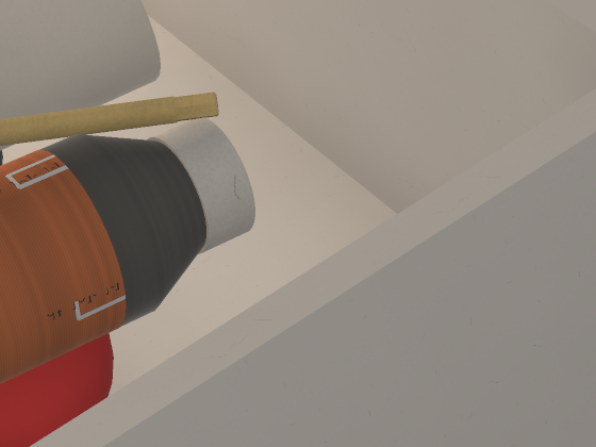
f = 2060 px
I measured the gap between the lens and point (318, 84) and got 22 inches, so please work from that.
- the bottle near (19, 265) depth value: 17.5 inches
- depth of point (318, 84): 22 inches
